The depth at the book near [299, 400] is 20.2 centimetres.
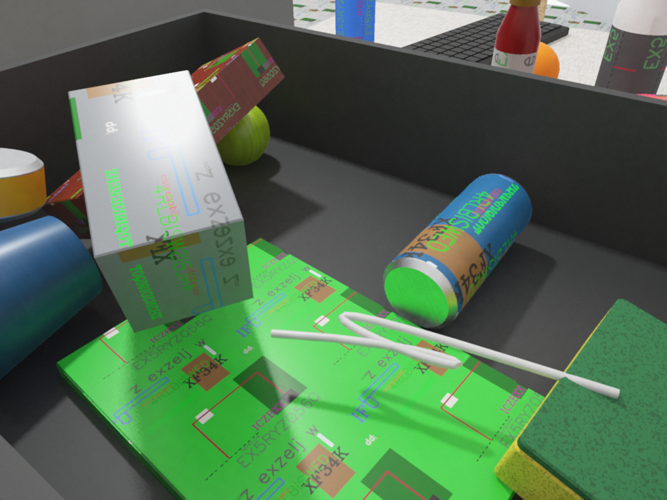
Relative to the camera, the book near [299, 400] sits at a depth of 20.2 centimetres.
